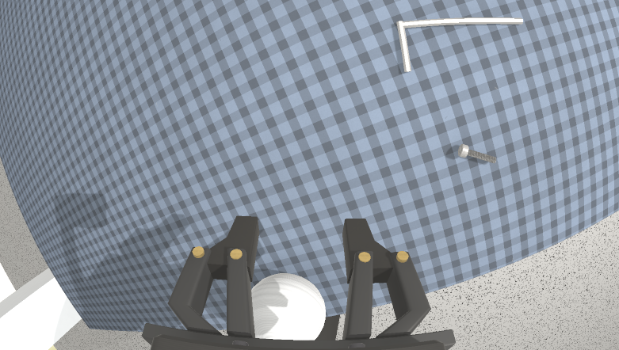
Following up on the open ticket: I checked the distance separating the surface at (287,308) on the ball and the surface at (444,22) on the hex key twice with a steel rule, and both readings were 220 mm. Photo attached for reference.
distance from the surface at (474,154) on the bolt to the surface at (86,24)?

368 mm

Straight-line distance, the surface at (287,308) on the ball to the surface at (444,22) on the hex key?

220 mm

